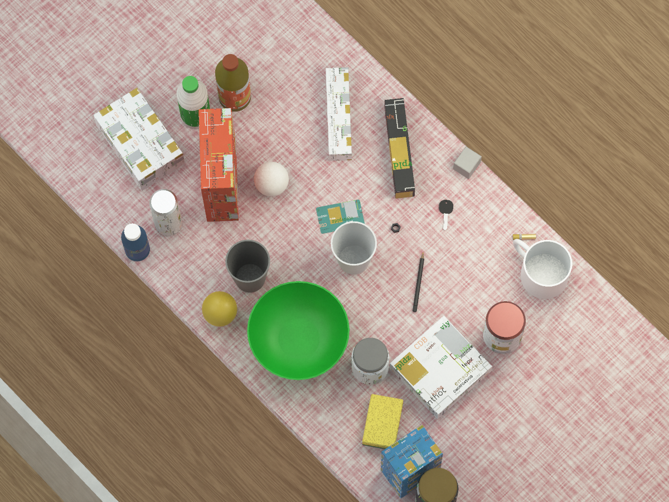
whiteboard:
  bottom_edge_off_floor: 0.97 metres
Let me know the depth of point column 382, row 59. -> 5.62 metres.
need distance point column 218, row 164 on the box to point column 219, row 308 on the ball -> 0.27 metres.
